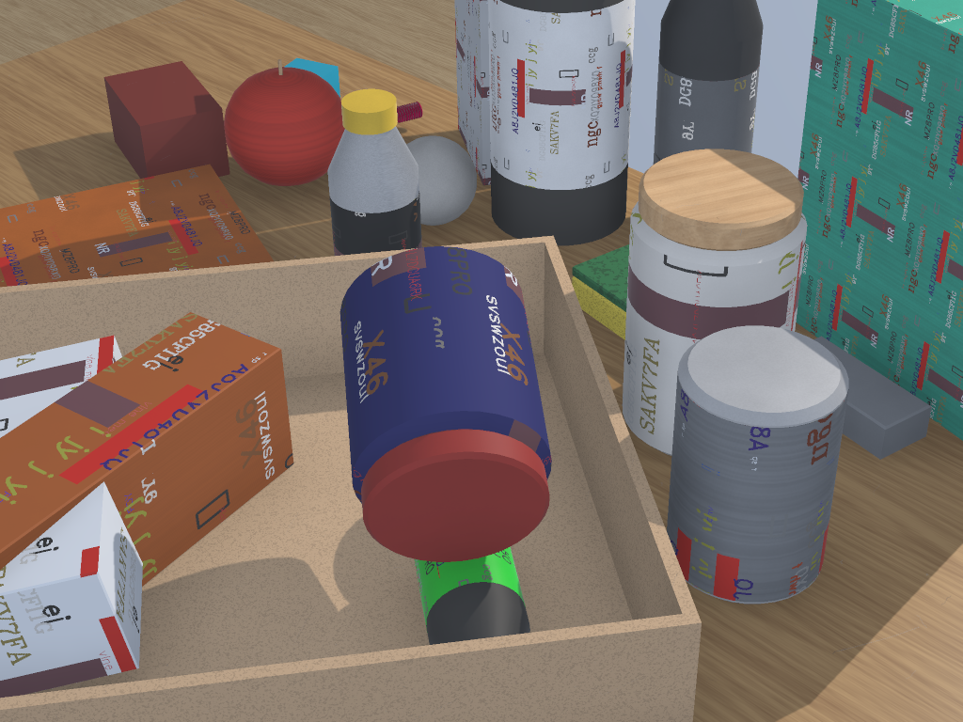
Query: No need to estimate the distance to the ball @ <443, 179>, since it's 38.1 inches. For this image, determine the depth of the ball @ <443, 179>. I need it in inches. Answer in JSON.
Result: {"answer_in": 38.1}
